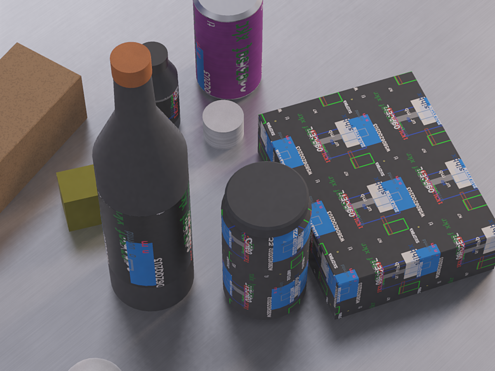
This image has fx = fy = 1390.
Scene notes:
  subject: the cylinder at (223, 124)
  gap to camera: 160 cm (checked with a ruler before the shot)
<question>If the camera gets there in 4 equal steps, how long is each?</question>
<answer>It works out to 40 cm.</answer>
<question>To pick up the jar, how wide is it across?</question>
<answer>8.8 cm wide.</answer>
